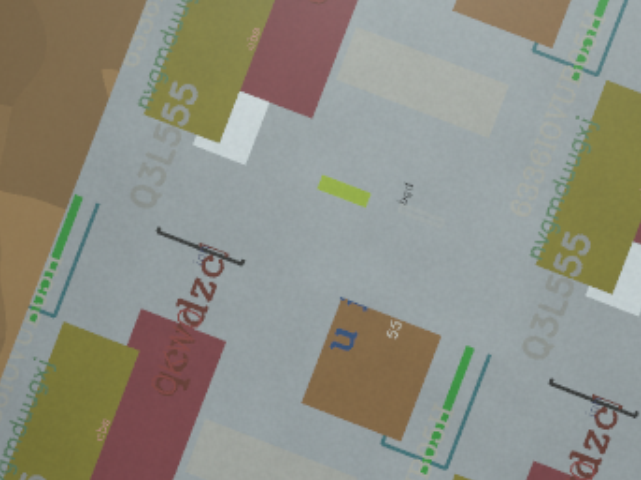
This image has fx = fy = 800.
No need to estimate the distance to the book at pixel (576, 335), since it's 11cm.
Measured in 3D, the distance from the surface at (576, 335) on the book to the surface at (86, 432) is 7cm.
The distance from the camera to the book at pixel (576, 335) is 11cm.
